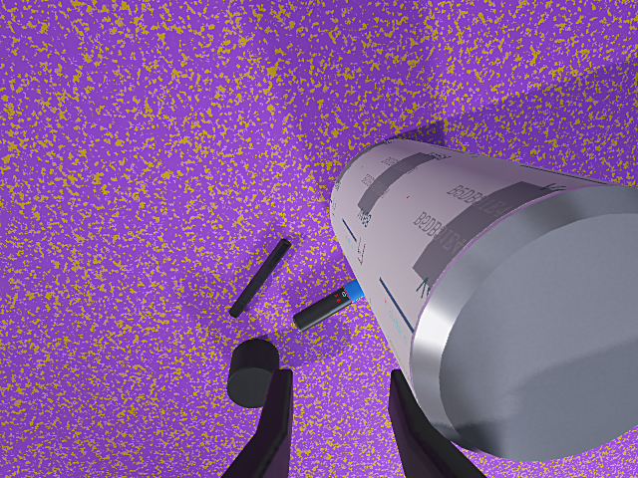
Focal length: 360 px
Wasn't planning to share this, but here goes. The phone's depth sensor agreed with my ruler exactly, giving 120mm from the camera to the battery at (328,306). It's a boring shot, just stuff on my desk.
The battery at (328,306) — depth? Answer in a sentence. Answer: It's 120mm, as stated.
